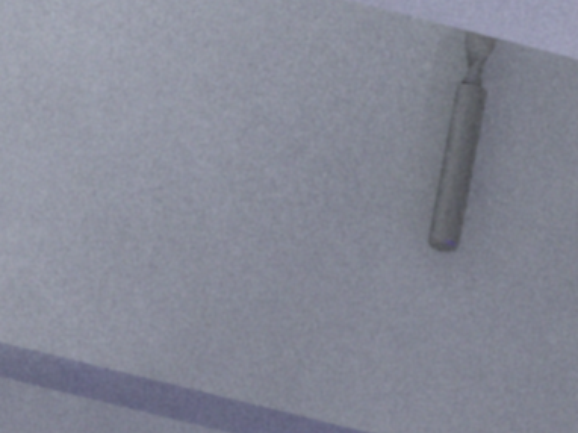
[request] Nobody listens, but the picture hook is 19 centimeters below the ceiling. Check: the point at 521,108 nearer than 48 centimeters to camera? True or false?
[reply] True.
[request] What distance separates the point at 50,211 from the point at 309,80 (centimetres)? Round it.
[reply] 5
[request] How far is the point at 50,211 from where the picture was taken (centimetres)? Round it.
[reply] 39
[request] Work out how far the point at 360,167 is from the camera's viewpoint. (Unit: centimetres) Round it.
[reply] 40
